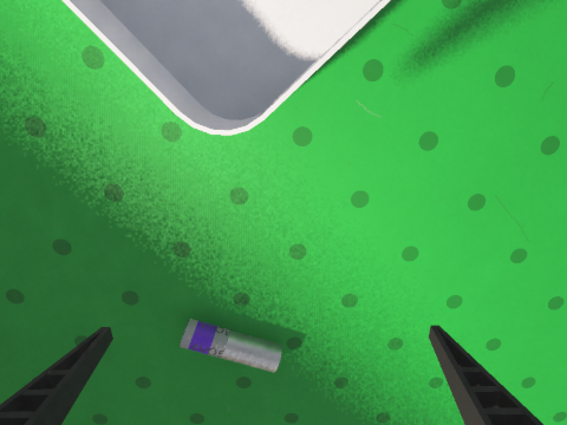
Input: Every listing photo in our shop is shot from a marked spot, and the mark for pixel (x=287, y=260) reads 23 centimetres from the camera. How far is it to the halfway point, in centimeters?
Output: 11.5
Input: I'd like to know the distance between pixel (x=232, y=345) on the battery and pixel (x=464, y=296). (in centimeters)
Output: 15.9
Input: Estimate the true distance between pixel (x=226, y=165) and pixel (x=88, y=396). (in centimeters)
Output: 20.6
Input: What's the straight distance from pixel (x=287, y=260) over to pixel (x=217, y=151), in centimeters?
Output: 8
